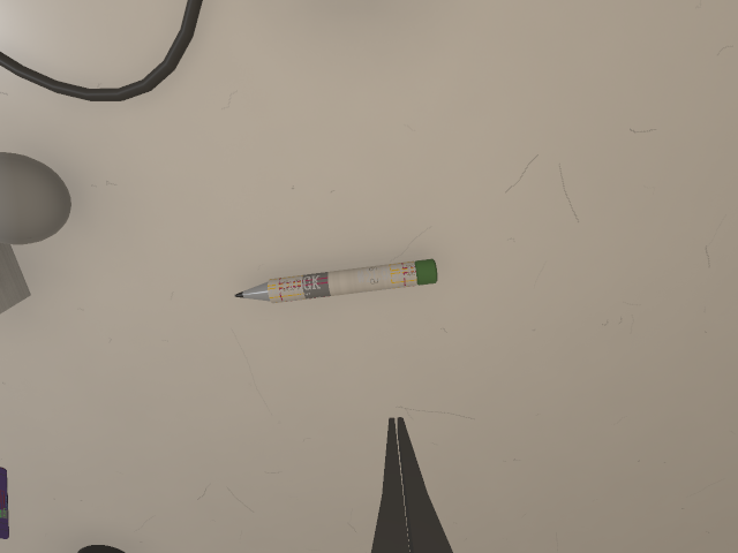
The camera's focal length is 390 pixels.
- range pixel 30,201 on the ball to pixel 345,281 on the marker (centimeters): 13.8
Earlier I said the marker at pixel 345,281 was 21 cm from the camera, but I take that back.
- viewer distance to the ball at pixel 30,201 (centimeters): 16.1
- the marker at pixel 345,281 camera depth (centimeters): 20
